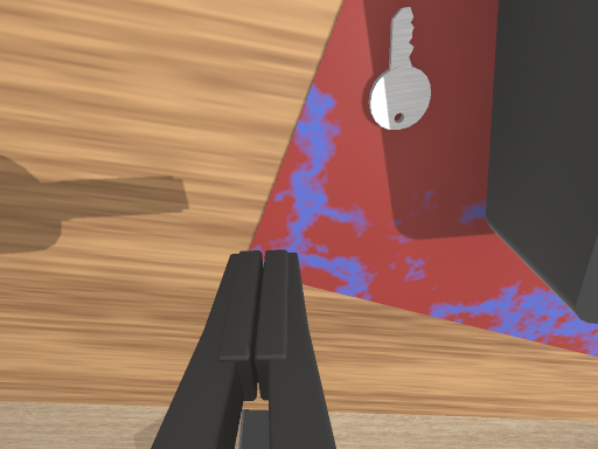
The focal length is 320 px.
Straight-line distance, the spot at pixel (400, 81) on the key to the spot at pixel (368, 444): 215.5 cm.
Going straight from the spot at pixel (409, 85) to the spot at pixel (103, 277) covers 17.6 cm.
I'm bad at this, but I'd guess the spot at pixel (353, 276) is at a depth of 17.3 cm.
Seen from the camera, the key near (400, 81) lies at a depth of 12 cm.
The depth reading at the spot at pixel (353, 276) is 18 cm.
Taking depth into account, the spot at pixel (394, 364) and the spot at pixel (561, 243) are 15.5 cm apart.
